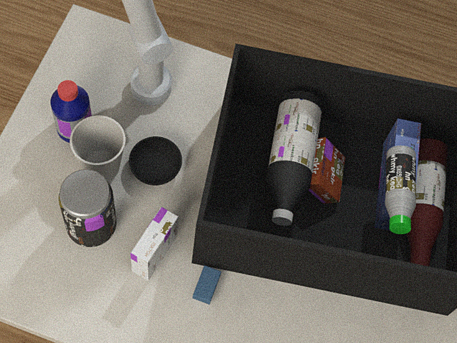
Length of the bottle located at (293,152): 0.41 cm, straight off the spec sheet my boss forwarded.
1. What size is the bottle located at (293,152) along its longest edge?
0.41 cm can't be right. It looks like about 21.6 cm.
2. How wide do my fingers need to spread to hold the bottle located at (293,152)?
Roughly 6.7 cm
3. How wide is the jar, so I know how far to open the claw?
Roughly 7.5 cm
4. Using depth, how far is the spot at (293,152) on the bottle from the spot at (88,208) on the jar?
Roughly 31.6 cm
